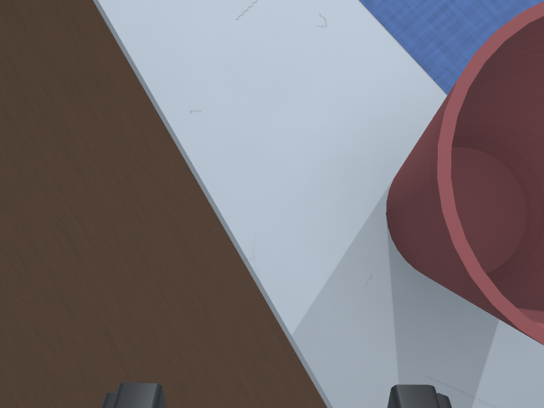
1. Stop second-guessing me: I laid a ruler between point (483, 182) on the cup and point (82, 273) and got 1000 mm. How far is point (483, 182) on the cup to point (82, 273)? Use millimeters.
1000 mm
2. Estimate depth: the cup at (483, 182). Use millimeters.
Approx. 207 mm
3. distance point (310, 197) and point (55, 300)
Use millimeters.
Approx. 994 mm
